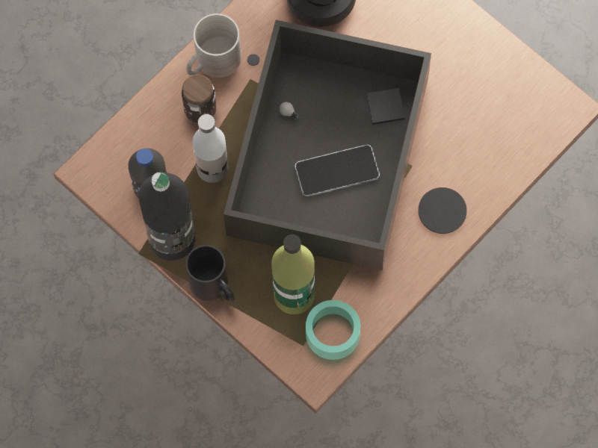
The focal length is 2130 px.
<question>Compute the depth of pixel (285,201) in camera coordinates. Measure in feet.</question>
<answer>13</answer>
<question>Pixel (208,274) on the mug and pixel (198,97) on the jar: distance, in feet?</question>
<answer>1</answer>
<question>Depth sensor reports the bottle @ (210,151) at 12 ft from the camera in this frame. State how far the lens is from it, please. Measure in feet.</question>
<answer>12</answer>
